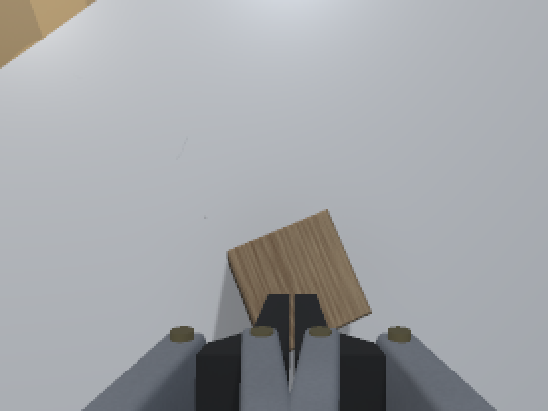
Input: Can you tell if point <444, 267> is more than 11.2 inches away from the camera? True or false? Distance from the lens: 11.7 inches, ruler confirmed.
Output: true
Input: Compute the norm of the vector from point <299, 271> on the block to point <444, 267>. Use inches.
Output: 3.5 inches
